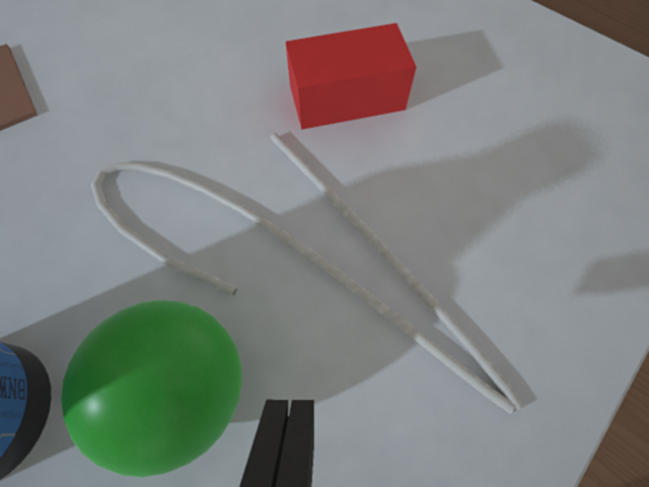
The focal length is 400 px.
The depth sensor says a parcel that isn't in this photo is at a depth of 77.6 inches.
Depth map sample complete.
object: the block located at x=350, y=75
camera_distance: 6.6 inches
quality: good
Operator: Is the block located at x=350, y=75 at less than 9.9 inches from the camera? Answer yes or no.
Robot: Yes.
